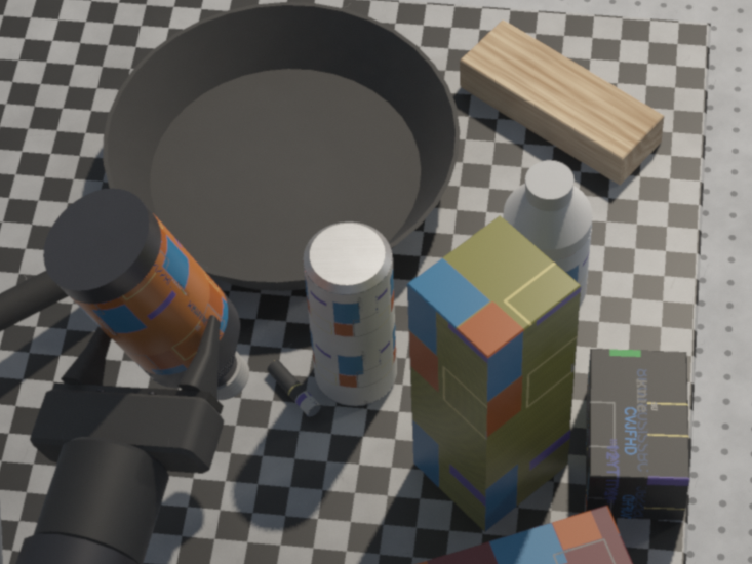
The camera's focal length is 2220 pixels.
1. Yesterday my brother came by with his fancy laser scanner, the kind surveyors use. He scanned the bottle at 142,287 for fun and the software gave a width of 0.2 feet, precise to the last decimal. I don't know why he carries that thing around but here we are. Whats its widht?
0.2 feet
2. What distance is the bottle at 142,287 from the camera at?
about 3.8 feet
